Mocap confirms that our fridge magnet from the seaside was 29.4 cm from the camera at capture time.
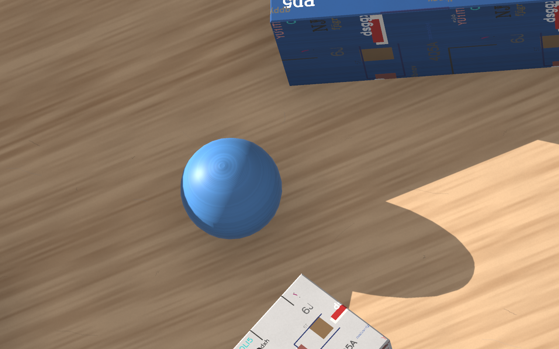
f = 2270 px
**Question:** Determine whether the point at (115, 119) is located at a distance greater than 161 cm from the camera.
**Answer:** no

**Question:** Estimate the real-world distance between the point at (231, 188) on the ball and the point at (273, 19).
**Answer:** 9.8 cm

